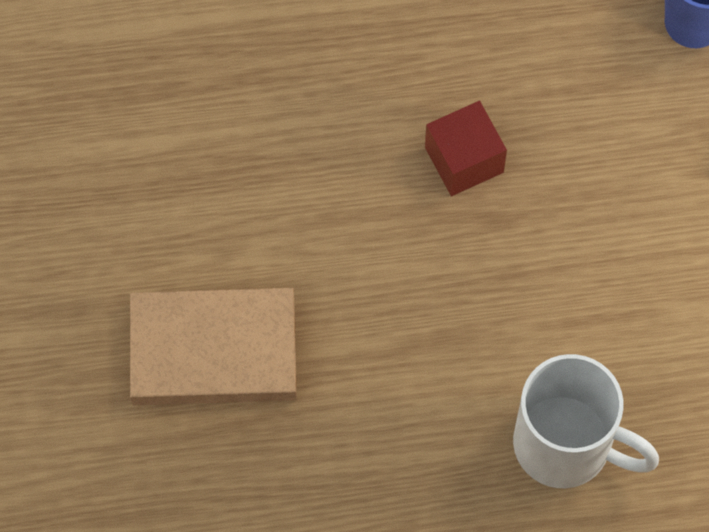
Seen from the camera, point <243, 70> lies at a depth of 6.4 feet.
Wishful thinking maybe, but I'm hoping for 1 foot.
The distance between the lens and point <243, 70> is 6.4 feet.
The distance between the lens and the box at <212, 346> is 6.1 feet.
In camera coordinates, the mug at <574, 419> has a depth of 6.1 feet.
